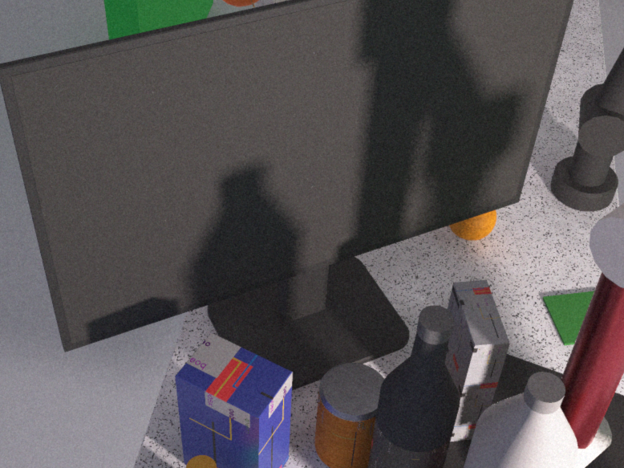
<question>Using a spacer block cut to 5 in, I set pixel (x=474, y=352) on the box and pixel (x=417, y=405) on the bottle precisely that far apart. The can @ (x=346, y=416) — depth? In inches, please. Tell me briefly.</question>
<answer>It's 37.7 in away.</answer>
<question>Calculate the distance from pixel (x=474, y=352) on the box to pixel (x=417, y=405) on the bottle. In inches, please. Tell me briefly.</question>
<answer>5 in</answer>
